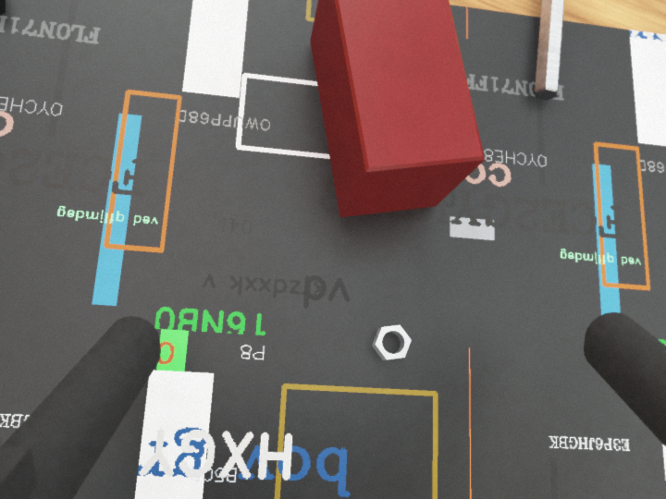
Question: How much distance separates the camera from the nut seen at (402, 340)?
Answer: approximately 179 mm

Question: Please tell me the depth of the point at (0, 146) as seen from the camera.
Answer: approximately 178 mm

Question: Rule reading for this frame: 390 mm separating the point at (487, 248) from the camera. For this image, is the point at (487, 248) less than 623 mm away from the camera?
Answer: yes

